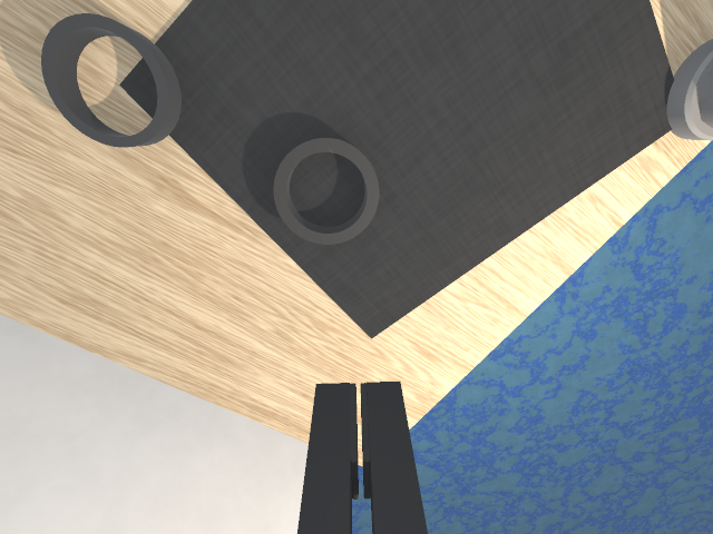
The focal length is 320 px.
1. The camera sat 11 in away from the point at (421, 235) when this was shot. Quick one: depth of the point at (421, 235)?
11 in
